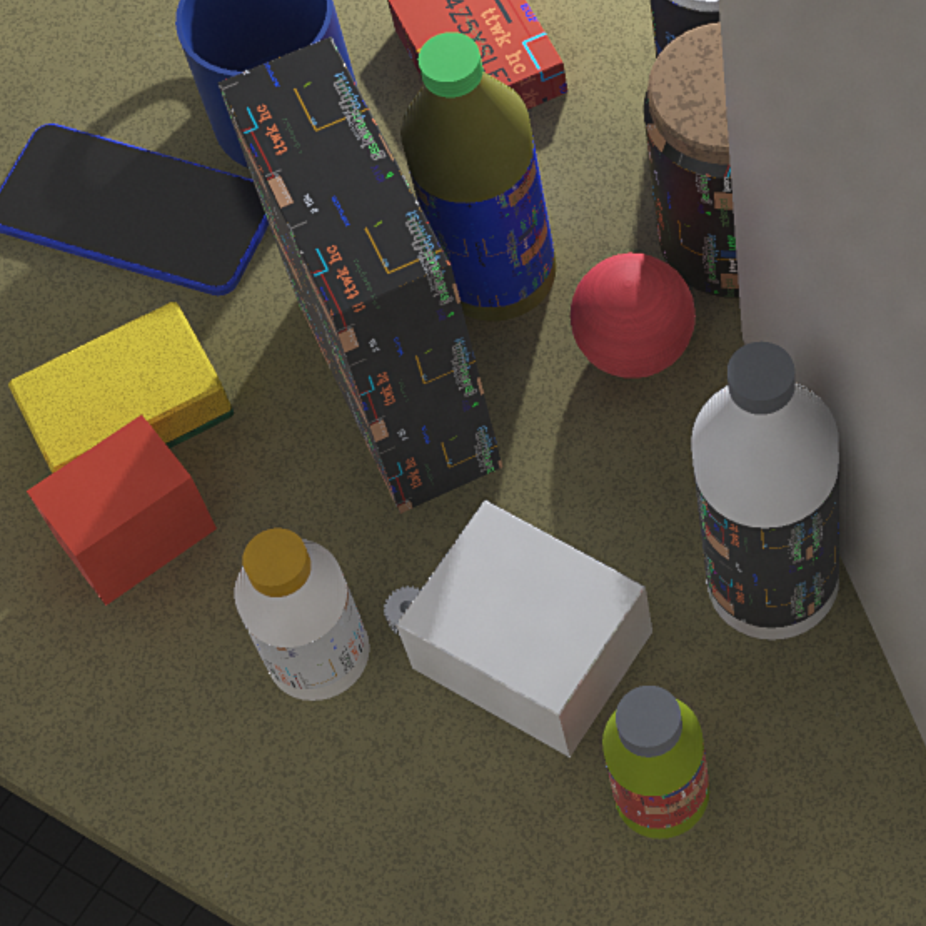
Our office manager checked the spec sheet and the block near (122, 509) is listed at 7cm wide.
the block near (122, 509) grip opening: 7cm
